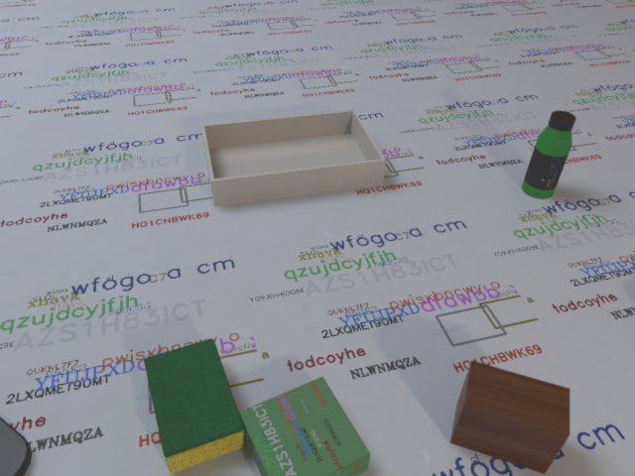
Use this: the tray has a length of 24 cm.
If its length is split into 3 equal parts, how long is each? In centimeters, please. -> Going by the figure you gave, it's 8 cm.
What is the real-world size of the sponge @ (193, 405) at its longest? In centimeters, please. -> 10 cm end to end.
